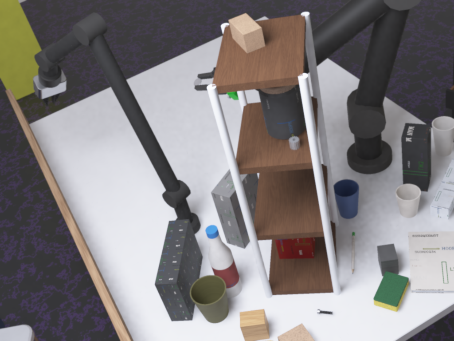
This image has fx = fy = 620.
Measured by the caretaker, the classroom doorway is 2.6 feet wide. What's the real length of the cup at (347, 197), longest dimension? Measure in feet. around 0.4 feet
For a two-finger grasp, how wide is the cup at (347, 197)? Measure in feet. around 0.2 feet
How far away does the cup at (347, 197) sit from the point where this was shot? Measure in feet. around 5.5 feet
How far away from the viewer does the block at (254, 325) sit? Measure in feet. around 4.8 feet
